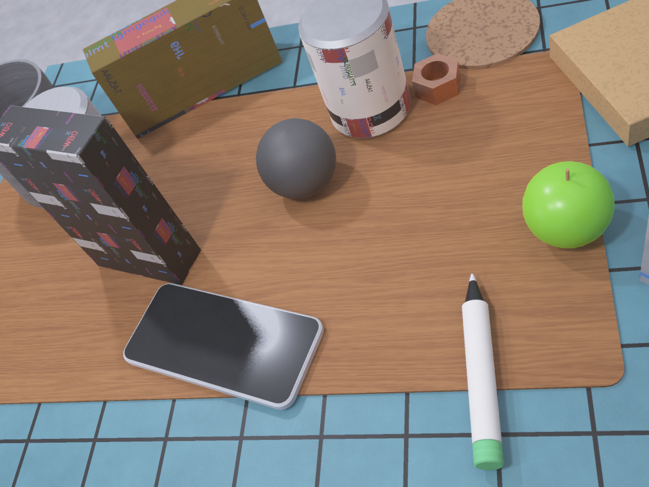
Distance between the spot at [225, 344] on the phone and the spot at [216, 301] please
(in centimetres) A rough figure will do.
4 centimeters.
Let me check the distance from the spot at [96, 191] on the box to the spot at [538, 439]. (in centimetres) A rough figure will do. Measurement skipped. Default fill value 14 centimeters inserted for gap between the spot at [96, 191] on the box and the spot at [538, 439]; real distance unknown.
34 centimeters.
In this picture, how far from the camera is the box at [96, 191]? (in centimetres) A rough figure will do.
51 centimeters.
